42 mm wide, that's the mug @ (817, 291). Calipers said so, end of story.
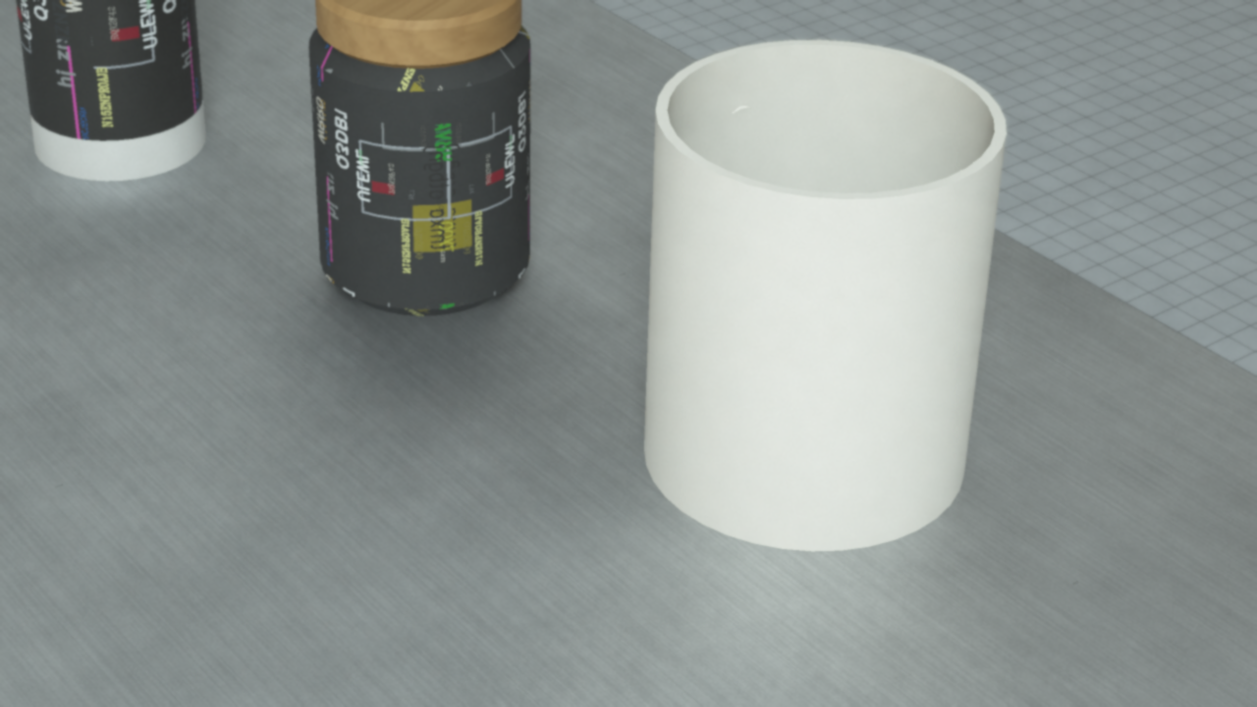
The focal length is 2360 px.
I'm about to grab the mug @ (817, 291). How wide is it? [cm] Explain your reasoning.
True size ≈ 4.2 cm (your figure)
There's nothing to calculate: the width is 4.2 cm.
